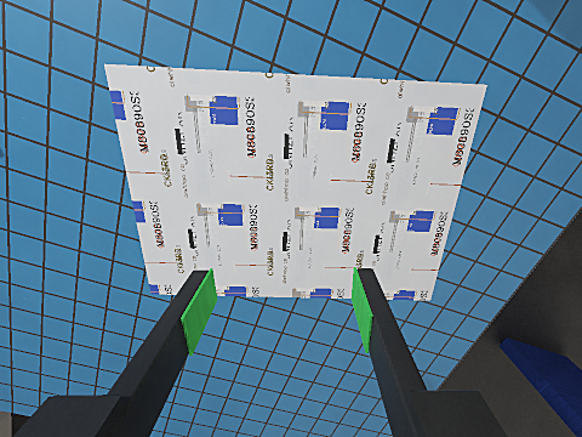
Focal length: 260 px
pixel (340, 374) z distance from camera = 32.2 centimeters
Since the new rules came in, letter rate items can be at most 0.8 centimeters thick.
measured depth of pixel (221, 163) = 23.3 centimeters
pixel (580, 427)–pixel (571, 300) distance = 52.7 centimeters
